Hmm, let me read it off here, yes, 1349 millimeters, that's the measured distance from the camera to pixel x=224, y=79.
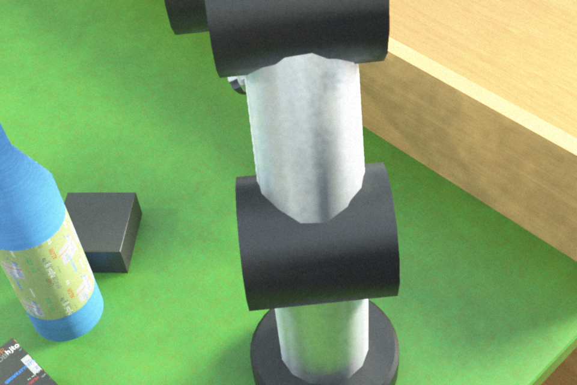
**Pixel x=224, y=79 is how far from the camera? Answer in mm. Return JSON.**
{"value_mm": 1349}

